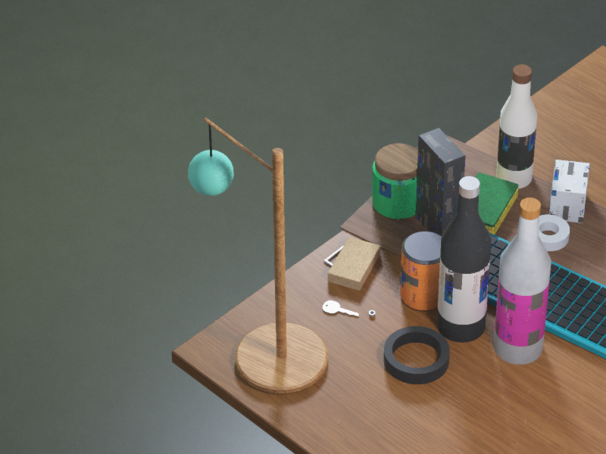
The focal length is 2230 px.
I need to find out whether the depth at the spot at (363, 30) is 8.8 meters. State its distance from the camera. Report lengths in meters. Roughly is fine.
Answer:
5.3 meters
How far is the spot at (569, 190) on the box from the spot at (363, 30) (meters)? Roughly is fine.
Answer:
1.7 meters
